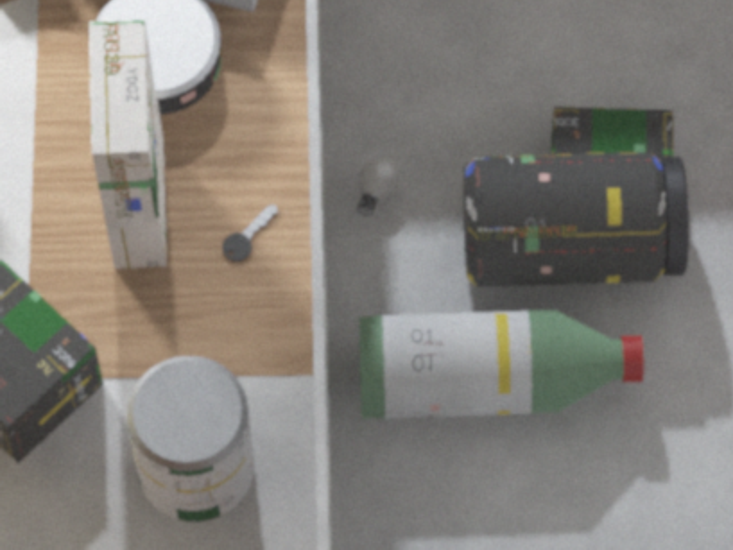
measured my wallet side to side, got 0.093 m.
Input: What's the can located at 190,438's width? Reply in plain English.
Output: It measures about 0.07 m.
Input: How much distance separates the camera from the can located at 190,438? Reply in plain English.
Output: Its depth is about 2.03 m.
